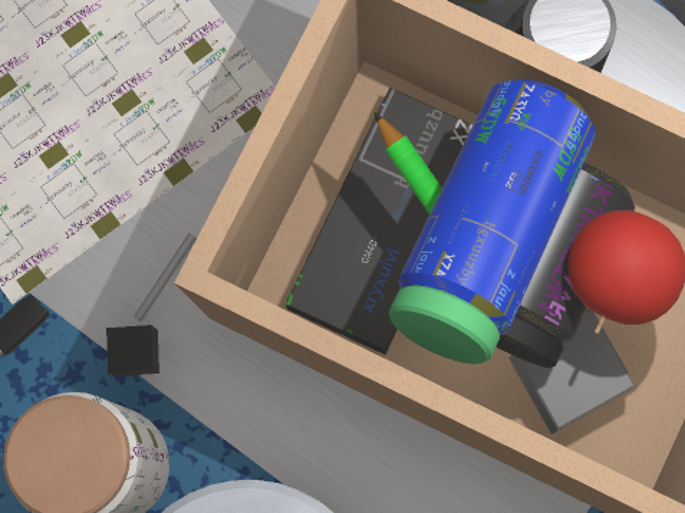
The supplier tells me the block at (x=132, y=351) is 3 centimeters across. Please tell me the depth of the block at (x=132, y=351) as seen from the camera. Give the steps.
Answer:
Actual span = 3.0 cm (as stated)
Opposite edges: (108, 352), (157, 349)
Span in pixels = sqrt((157 - 108)^2 + (352 - 349)^2) = 49 px
Focal length ≈ 1790 px
Depth = focal length * actual span / span in pixels = 1790 * 3.0 / 49 = 109.6 cm
